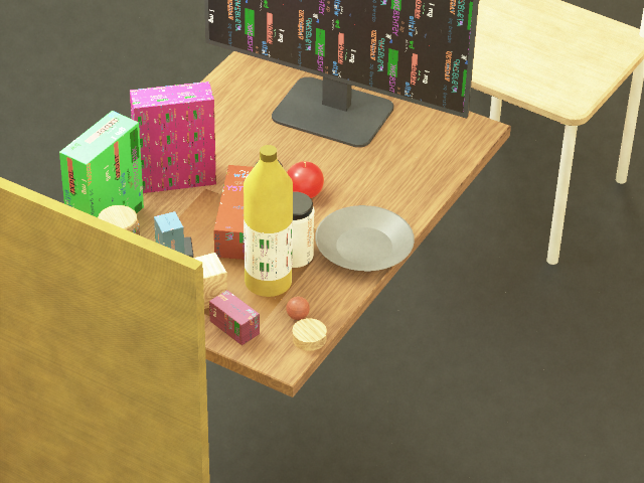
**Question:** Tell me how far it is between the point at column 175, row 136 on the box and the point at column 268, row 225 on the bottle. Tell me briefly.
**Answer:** Looks like 0.36 metres.

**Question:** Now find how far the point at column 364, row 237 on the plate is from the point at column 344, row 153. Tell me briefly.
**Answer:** approx 0.26 metres

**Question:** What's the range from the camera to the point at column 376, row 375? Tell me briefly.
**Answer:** Close to 4.2 metres.

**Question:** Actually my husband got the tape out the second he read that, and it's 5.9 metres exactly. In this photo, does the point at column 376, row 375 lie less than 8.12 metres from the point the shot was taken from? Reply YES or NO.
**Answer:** YES

